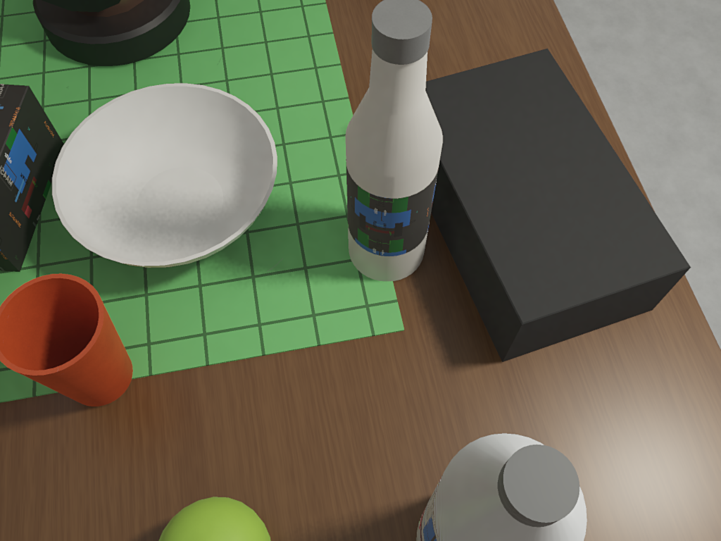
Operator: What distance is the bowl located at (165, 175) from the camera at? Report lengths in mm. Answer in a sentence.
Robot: The camera depth at the bowl located at (165, 175) is 575 mm.
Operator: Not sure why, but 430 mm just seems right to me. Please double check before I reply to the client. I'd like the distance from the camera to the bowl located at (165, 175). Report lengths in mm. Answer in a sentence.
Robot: The distance from the camera to the bowl located at (165, 175) is 575 mm.
